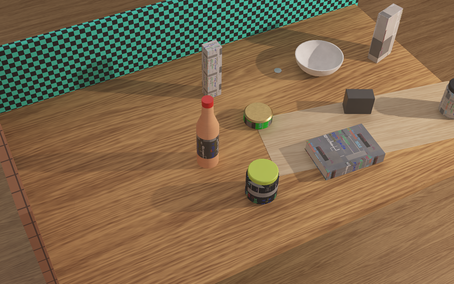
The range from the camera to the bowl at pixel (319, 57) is 1.95 m.
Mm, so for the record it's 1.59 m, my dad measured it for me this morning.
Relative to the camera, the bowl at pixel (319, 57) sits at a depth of 1.59 m.
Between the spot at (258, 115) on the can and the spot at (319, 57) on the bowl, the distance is 0.3 m.
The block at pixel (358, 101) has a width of 0.07 m.
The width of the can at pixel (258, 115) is 0.07 m.
